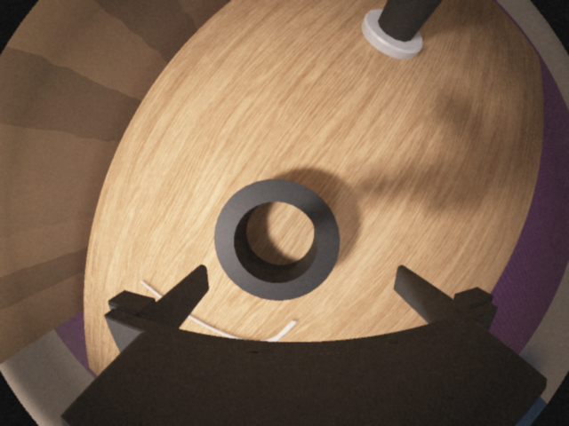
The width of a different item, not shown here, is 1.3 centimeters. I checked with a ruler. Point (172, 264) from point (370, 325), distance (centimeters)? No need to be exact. 28 centimeters
